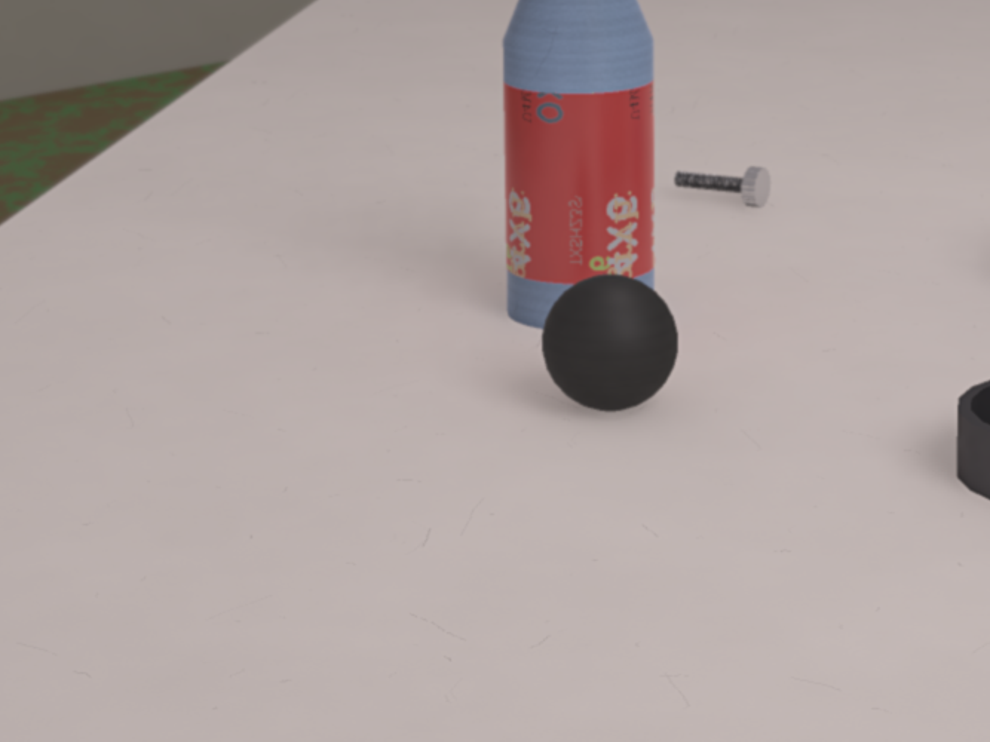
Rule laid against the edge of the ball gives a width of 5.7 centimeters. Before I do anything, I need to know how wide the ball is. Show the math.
Actual size = 5.7 cm (as stated)
No estimate is needed, so the answer is 5.7 cm.
